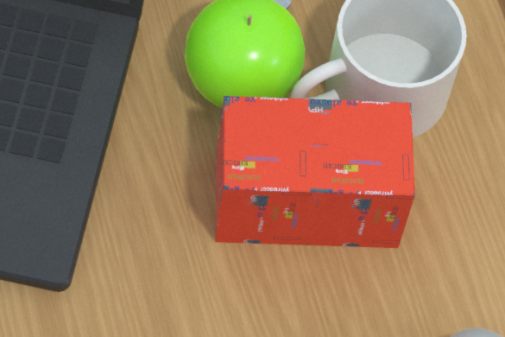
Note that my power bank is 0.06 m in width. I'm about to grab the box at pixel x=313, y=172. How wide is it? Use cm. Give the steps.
Depth ≈ 138.3 cm
Opposite edges: (216, 168), (414, 175)
Size in the image = √((414 - 216)² + (175 - 168)²) = 198 px
Focal length ≈ 2170 px
Actual size = depth · size in the image / focal length = 138.3 · 198 / 2170 = 12.6 cm
